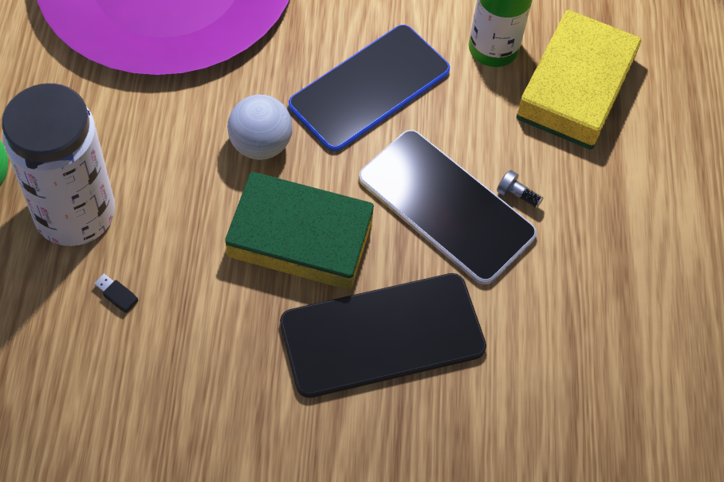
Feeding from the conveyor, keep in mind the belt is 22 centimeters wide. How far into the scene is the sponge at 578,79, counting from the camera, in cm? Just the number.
109.4
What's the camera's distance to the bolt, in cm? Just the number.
105.6
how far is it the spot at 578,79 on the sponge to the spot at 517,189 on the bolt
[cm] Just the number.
12
